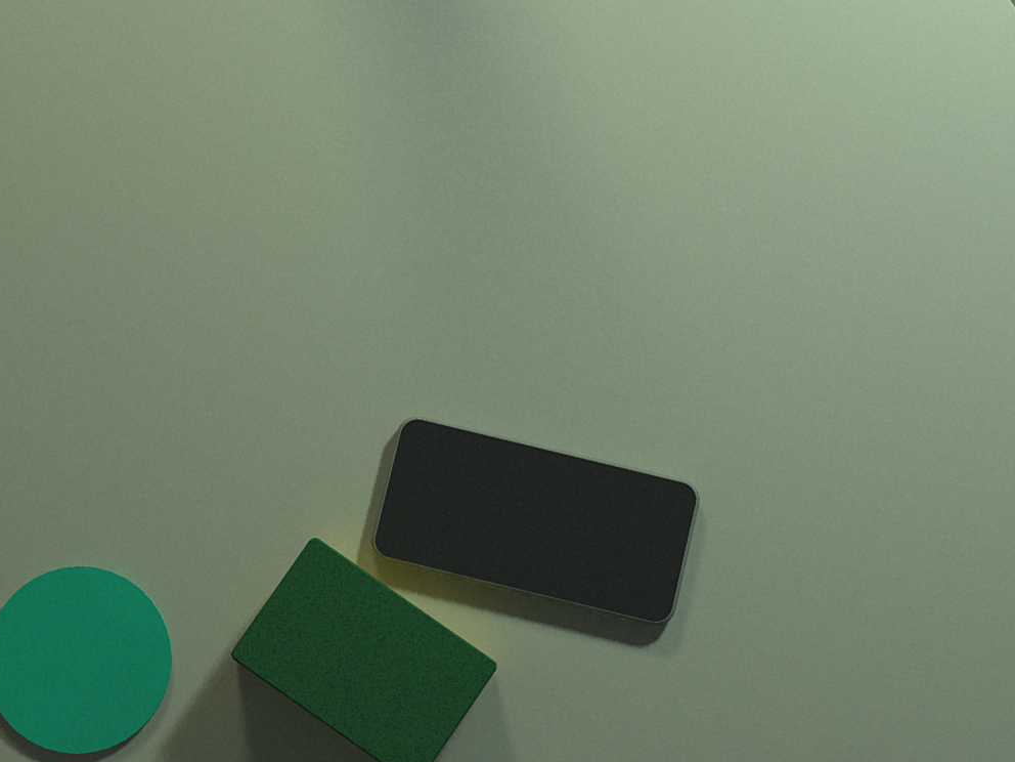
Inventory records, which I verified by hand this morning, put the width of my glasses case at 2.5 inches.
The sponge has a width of 2.7 inches.
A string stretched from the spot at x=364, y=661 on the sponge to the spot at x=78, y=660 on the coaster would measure 5.6 inches.
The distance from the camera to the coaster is 39.7 inches.
